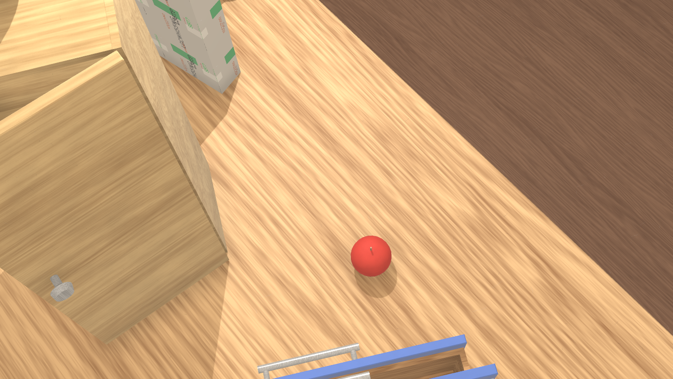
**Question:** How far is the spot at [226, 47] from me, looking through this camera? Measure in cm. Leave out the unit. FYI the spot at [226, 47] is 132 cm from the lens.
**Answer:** 132

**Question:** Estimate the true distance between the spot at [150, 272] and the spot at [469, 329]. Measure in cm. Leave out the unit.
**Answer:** 48

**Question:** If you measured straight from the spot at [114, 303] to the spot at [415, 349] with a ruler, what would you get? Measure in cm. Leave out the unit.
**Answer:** 43

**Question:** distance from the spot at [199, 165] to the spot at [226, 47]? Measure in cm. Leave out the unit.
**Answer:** 24

